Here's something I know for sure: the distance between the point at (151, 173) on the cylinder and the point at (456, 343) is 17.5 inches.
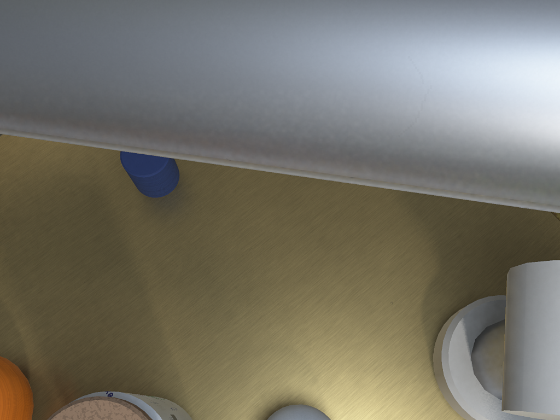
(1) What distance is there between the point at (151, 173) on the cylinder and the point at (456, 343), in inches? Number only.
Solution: 17.5
